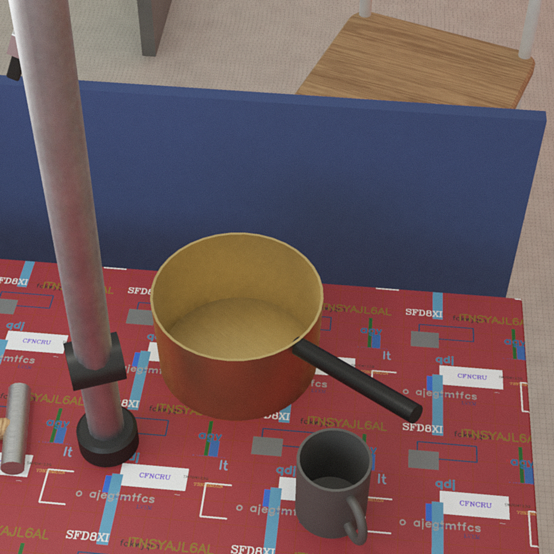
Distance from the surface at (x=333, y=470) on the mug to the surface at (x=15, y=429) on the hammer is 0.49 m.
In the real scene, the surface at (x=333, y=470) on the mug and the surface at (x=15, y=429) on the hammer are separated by 0.49 m, point to point.
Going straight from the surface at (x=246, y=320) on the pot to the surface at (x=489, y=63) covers 1.74 m.
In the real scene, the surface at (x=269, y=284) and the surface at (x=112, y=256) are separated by 0.49 m, point to point.
